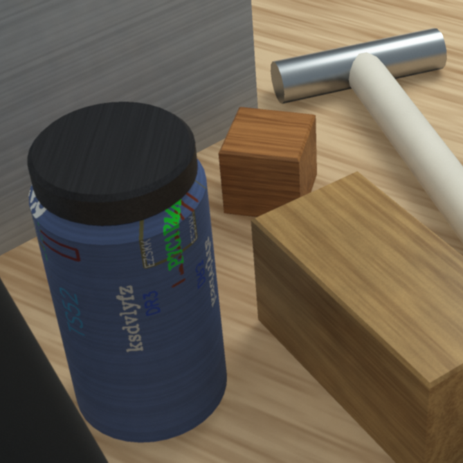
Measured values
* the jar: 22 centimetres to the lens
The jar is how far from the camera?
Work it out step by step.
Depth = 22.0 cm (from the question)
Answer: 22.0 cm
